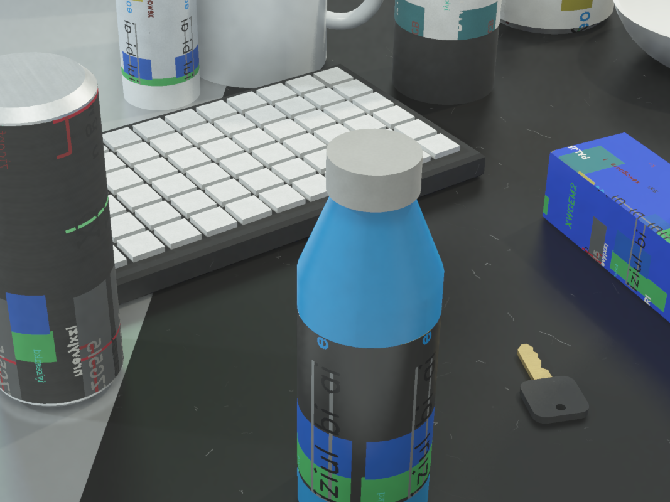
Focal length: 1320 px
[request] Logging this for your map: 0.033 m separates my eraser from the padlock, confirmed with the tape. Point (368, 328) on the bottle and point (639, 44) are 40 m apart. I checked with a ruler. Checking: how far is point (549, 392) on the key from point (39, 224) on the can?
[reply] About 0.213 m.
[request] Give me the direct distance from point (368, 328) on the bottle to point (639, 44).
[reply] About 0.429 m, going by the photo. Is 40 m a typo?
